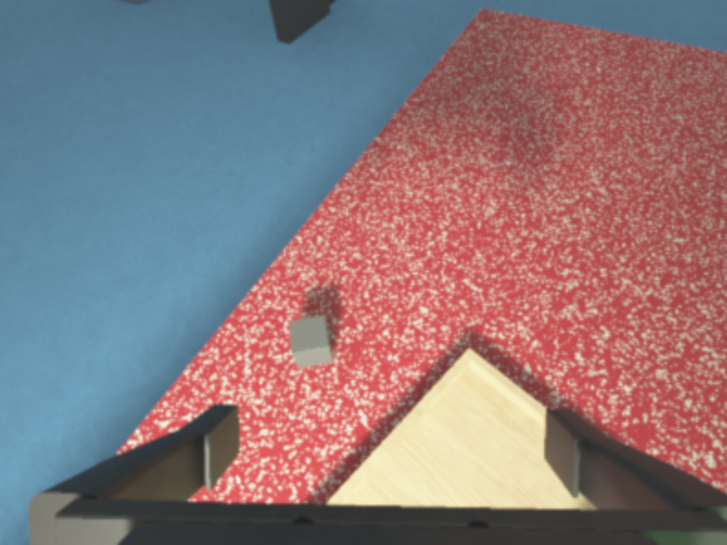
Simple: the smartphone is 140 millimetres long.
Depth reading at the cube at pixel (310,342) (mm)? 293 millimetres.
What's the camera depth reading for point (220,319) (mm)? 1057 millimetres.
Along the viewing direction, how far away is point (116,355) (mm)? 1012 millimetres.
